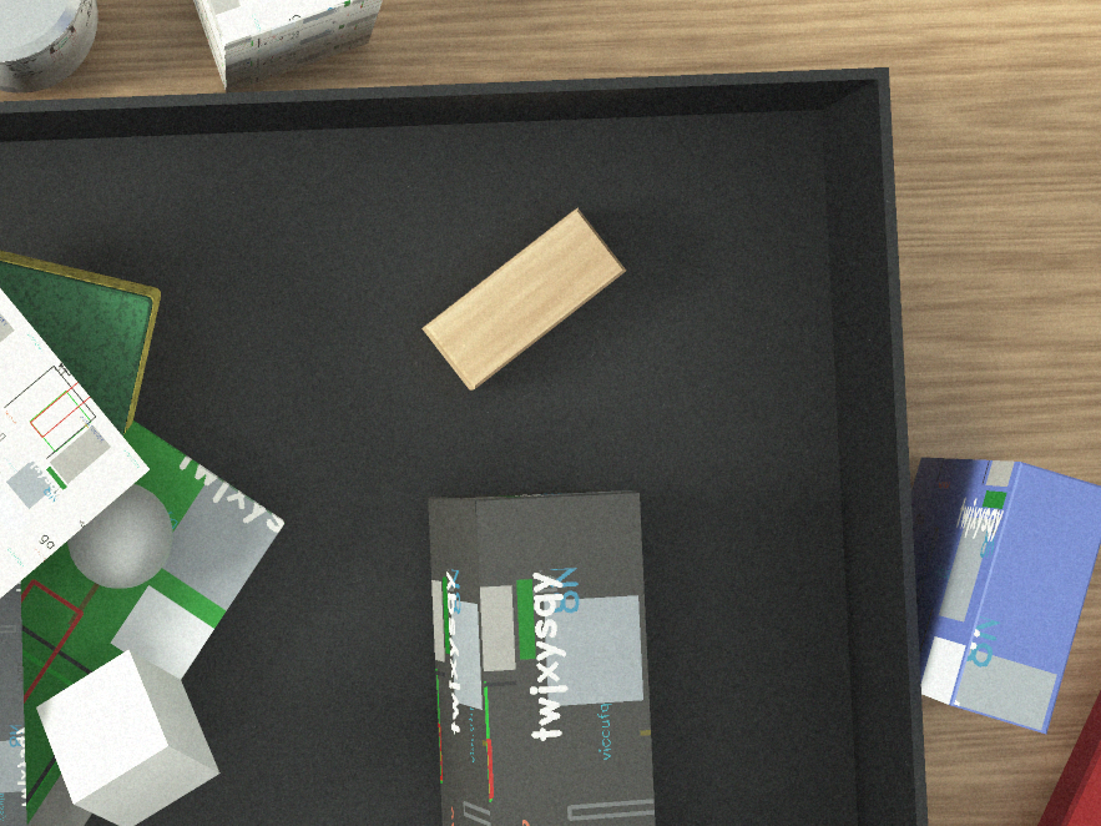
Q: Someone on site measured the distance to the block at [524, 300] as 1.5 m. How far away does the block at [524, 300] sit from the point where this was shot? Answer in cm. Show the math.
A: Depth ≈ 150.0 cm (as stated)
There's nothing to calculate: the depth is 150.0 cm.
